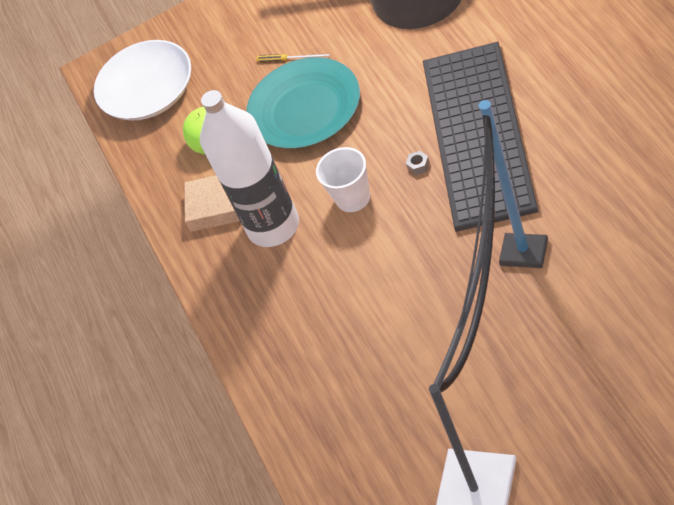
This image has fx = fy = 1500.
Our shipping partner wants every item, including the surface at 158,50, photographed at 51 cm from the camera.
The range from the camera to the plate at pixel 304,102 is 252 cm.
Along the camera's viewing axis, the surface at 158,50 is 265 cm out.
